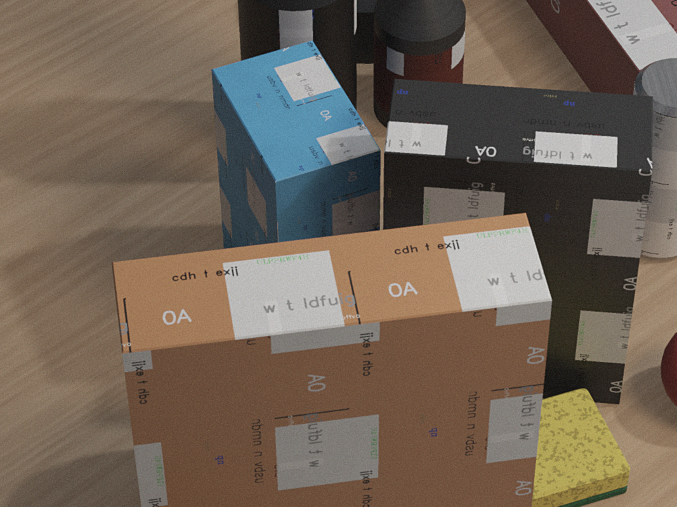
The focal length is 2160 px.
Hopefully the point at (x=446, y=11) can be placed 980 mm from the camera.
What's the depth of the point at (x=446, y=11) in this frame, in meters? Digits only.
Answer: 1.415
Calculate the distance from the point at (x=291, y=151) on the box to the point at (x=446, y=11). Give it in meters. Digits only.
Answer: 0.223
